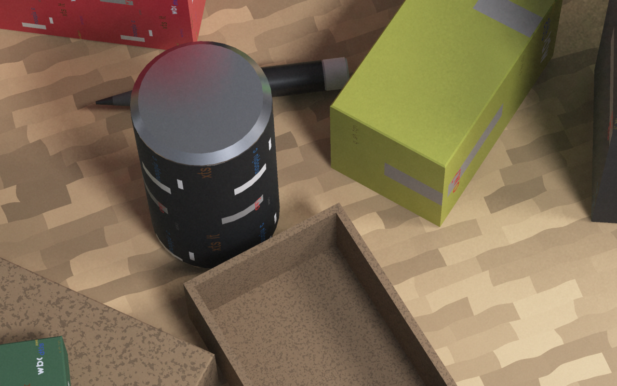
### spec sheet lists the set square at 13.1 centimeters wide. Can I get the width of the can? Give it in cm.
6.5 centimeters

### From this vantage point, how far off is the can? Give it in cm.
94.6 centimeters

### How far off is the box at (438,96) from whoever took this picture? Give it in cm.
101.9 centimeters

